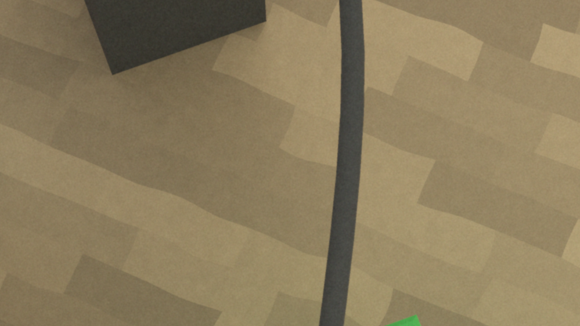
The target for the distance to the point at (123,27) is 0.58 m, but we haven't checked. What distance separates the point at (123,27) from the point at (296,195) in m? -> about 0.09 m
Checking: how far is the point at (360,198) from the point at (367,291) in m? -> about 0.036 m
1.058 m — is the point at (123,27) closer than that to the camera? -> yes
